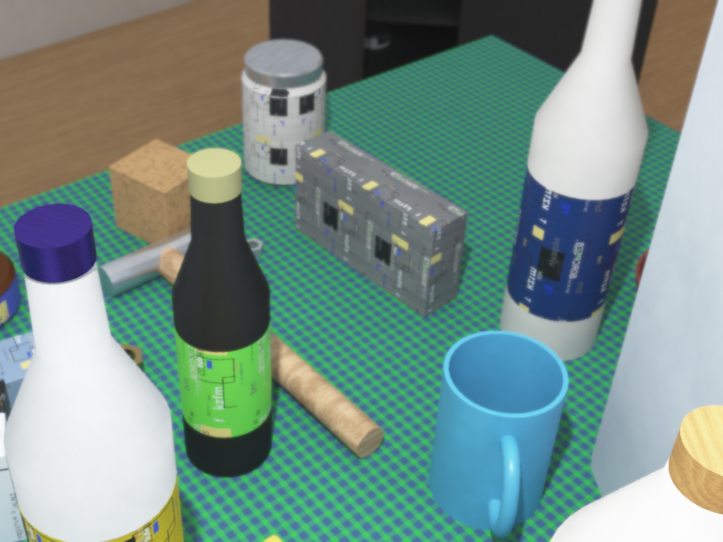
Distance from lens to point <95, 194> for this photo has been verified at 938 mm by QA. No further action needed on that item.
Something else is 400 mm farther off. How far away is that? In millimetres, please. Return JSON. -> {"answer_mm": 1338}
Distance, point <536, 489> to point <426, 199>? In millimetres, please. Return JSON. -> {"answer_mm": 250}
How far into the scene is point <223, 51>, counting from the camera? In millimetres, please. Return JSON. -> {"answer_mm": 3174}
